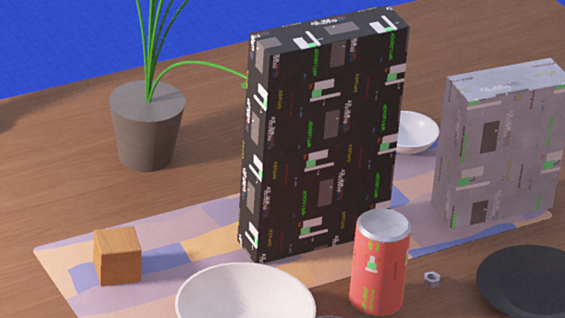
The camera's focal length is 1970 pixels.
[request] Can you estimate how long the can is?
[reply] ~0.13m
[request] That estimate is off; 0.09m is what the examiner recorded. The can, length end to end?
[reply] 0.09m
